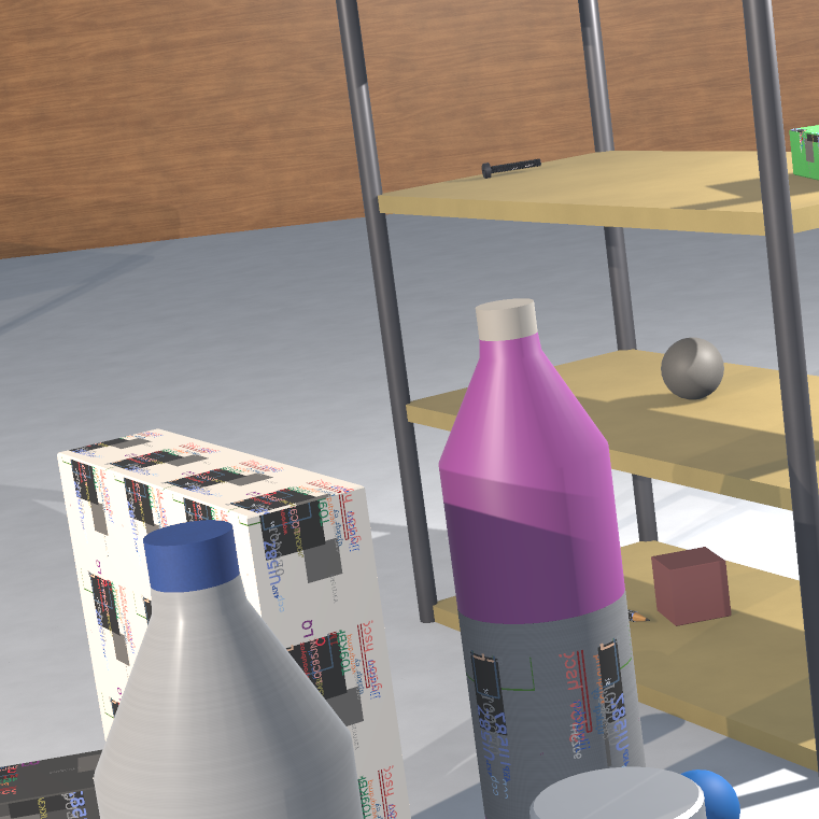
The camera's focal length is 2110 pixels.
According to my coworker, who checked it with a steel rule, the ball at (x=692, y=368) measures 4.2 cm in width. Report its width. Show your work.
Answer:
Real size ≈ 4.2 cm (your figure)
There's nothing to calculate: the width is 4.2 cm.
